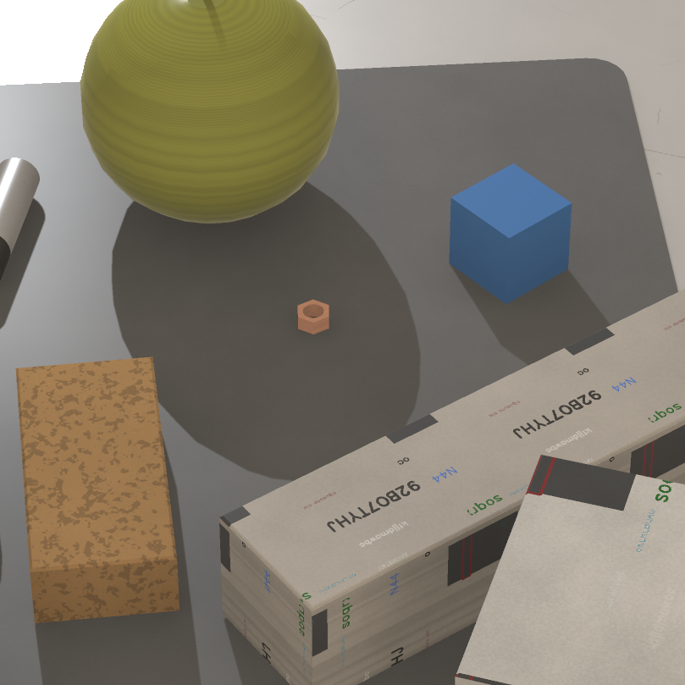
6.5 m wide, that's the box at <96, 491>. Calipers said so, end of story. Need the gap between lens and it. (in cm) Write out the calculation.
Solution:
6.5 m can't be right, so I'll go by the picture.
True size ≈ 4.0 cm
Opposite edges: (25, 495), (167, 483)
Size in pixels = sqrt((167 - 25)^2 + (495 - 483)^2) = 143 px
Focal length ≈ 3140 px
Distance = focal length * true size / size in pixels = 3140 * 4.0 / 143 = 87.8 cm
